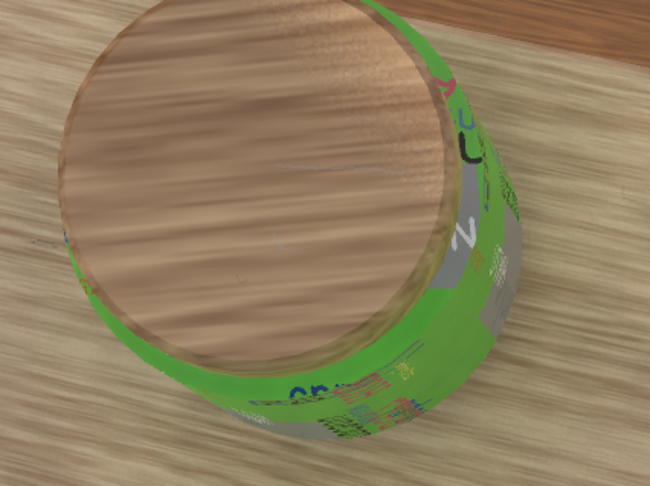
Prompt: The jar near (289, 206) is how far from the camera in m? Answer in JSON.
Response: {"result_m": 0.713}

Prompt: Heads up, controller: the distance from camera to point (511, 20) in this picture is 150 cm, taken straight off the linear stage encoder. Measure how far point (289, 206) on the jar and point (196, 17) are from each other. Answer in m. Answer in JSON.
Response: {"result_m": 0.043}

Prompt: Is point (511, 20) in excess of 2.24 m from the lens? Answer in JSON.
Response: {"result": false}

